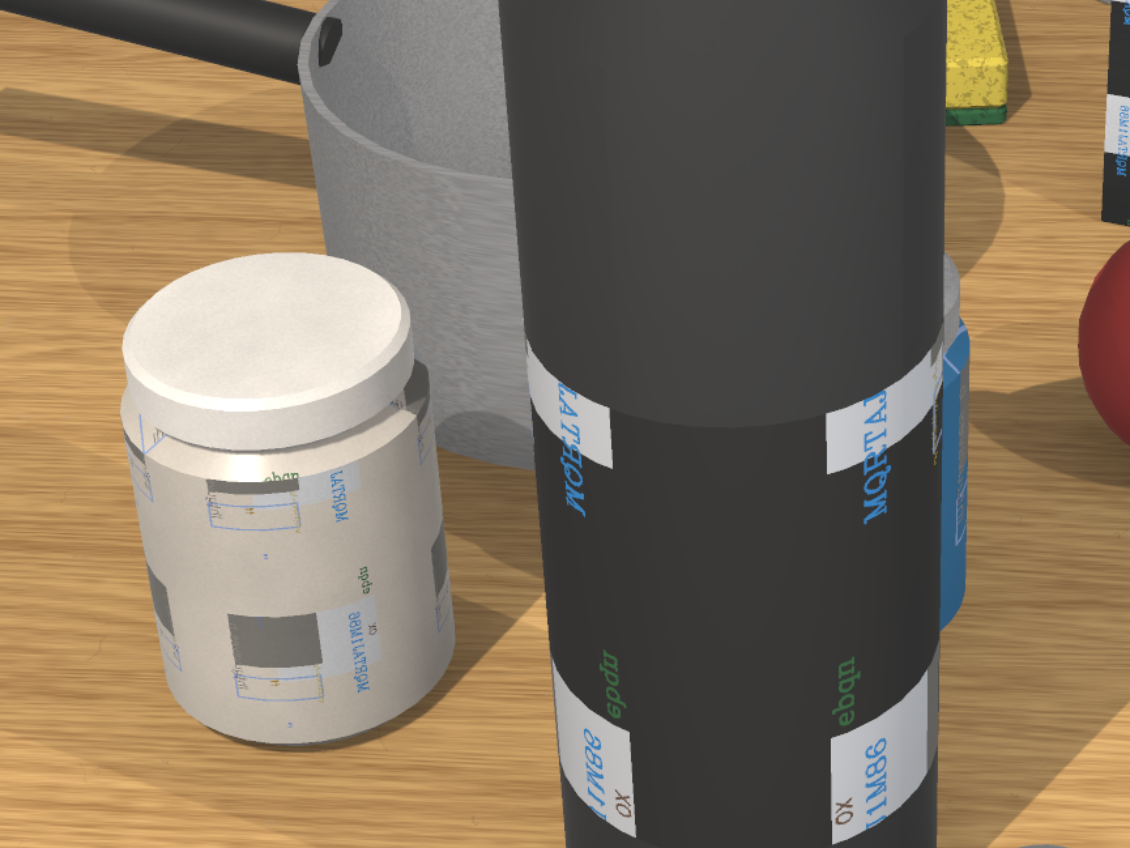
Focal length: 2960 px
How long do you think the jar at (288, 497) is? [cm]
12.2

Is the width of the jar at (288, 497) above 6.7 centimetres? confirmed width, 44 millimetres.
no

